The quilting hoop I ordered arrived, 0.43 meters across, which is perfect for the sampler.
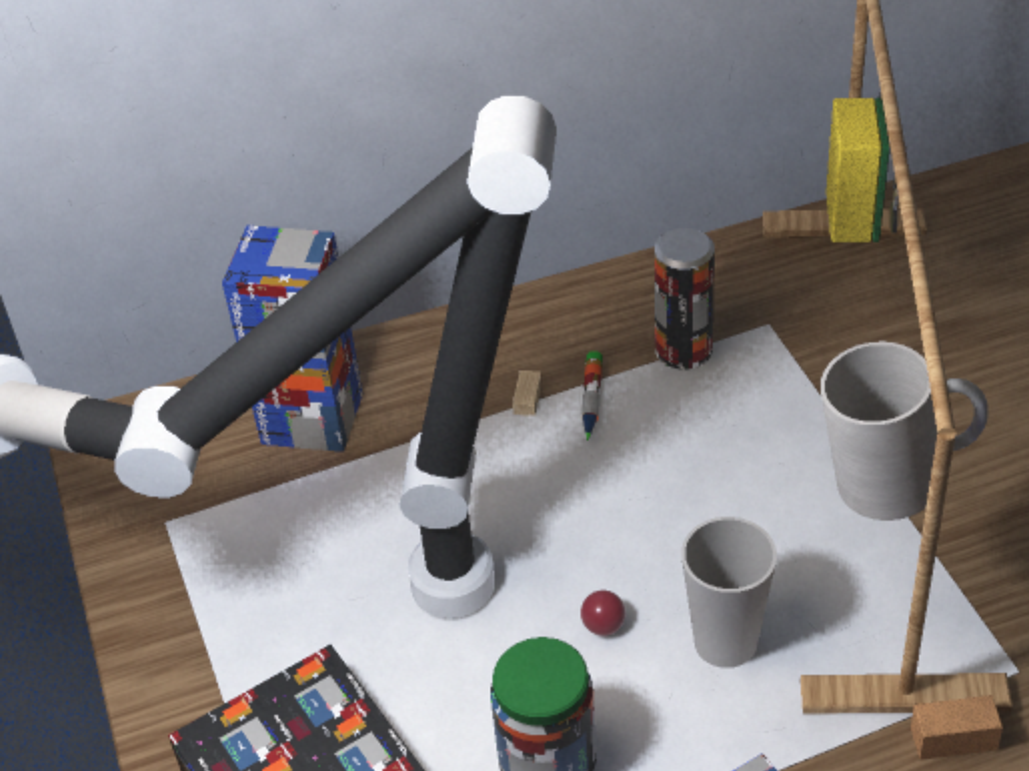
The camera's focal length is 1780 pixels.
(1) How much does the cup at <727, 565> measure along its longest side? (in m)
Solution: I'd say 0.12 meters.
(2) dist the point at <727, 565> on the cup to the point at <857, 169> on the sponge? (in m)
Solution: About 0.34 meters, straight-line.
